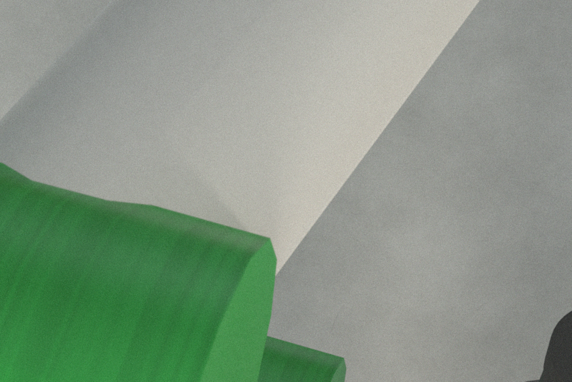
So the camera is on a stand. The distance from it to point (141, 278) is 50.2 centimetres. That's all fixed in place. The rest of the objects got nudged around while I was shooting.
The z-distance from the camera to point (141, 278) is 50.2 centimetres.
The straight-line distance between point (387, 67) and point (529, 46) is 53.9 centimetres.
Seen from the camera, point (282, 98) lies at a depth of 57.4 centimetres.
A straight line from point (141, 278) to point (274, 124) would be 8.3 centimetres long.
